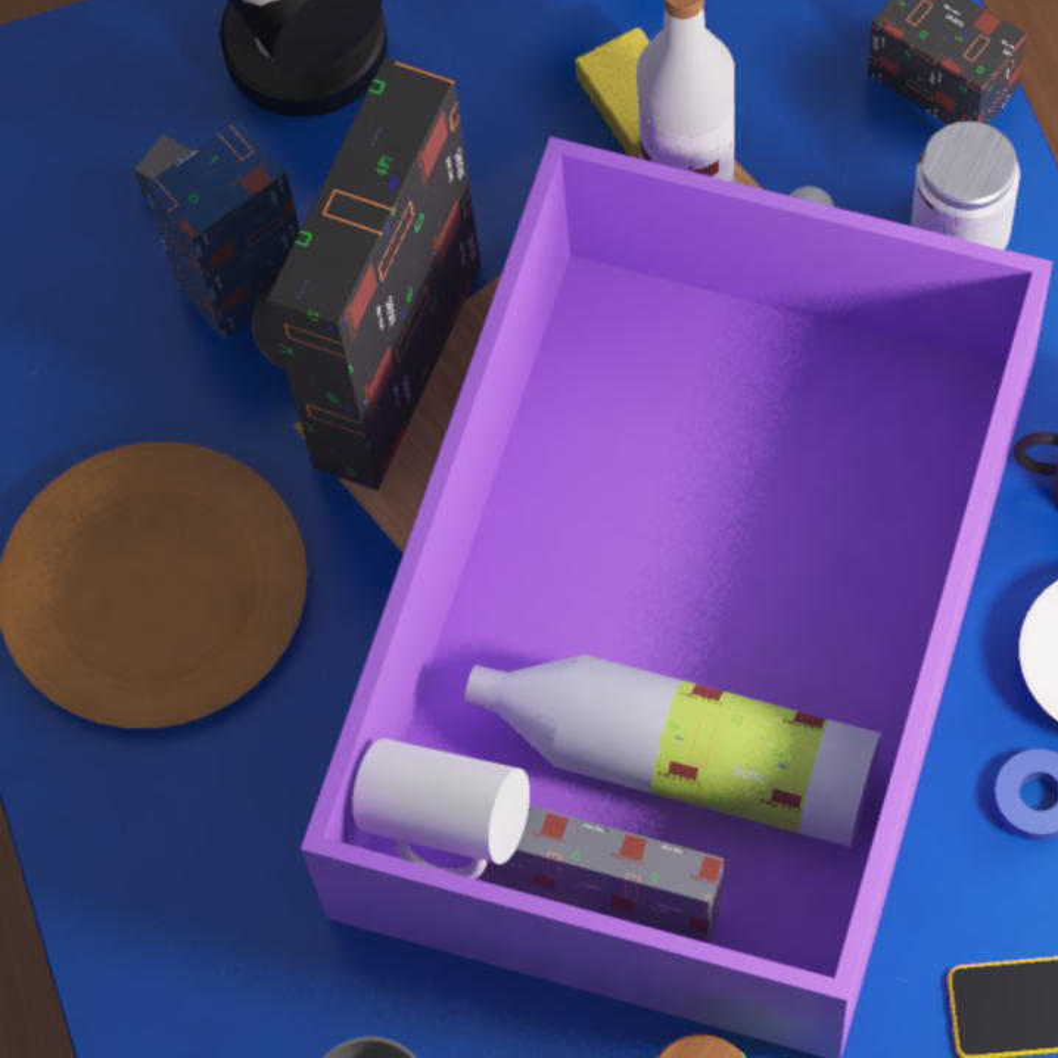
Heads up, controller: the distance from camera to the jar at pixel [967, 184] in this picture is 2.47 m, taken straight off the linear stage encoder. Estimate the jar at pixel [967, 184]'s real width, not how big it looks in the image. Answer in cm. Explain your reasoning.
Depth ≈ 247.0 cm (from the question)
Endpoints: (917, 173), (1016, 189)
Size in the image = √((1016 - 917)² + (189 - 173)²) = 100 px
Focal length ≈ 3350 px
Physical size = depth × size in the image / focal length = 247.0 × 100 / 3350 = 7.4 cm
